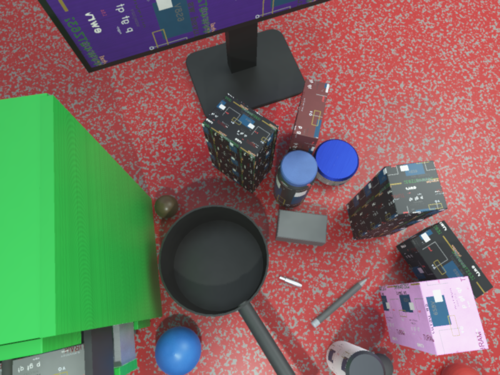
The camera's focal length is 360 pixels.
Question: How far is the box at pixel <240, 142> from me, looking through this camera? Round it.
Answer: 0.53 metres

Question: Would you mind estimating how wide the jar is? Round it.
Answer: 0.06 metres

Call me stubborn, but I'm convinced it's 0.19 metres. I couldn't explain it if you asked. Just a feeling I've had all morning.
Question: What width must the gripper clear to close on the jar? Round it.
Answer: 0.06 metres

